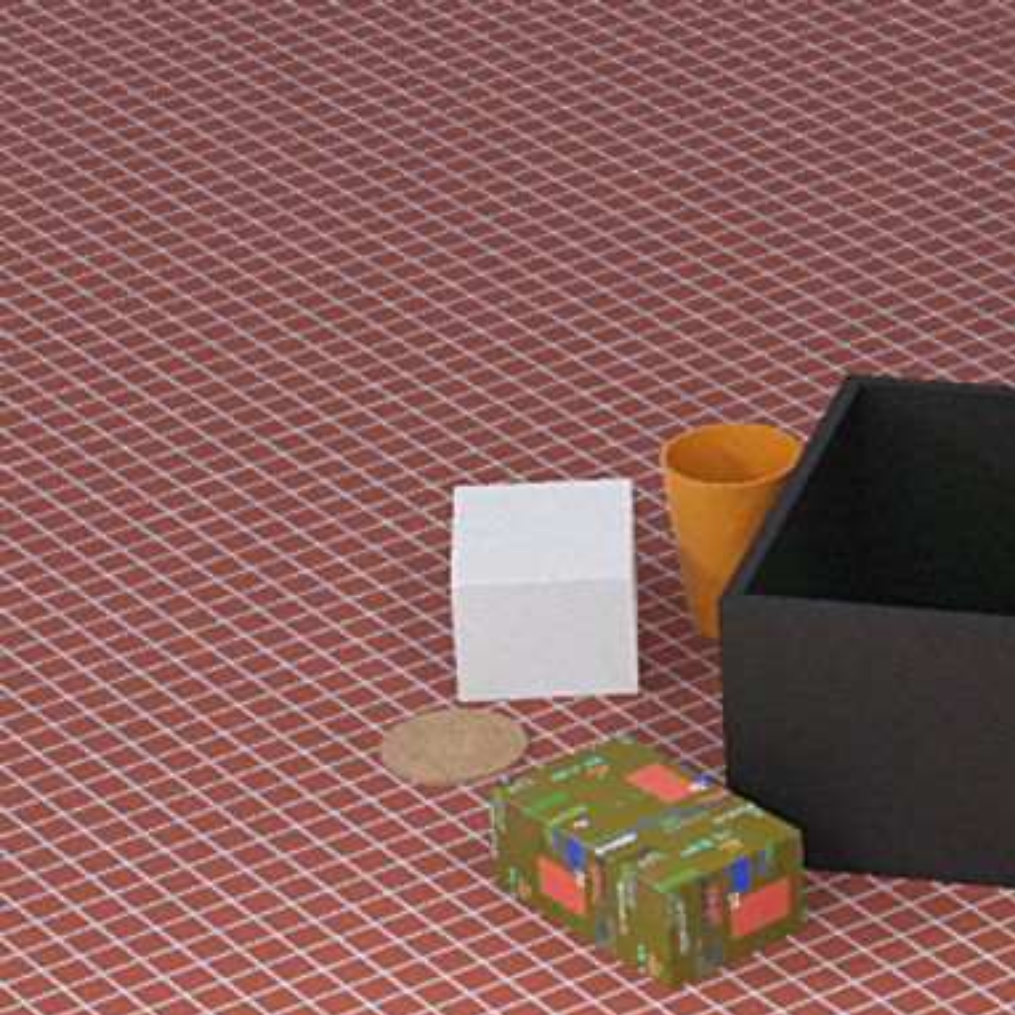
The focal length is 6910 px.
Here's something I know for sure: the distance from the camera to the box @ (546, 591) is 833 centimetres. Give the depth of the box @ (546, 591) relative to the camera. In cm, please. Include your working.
Distance = 833.0 cm (given)
So the depth is 833.0 cm.
